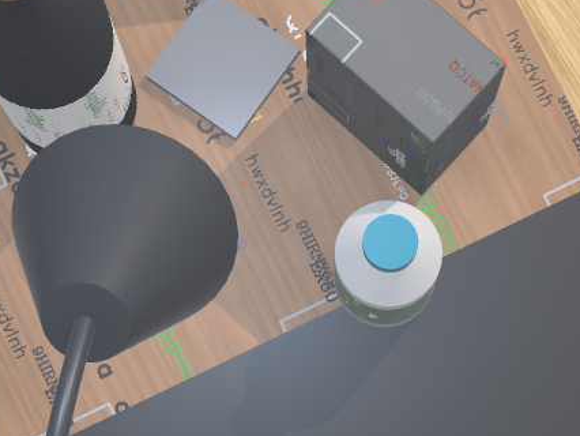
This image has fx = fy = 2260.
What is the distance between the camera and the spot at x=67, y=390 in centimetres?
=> 95.8 cm or so.
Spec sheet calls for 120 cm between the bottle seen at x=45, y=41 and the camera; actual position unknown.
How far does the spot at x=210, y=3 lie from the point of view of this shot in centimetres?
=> Its depth is about 136.6 cm.
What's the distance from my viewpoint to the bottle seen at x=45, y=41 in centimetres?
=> About 114.3 cm.
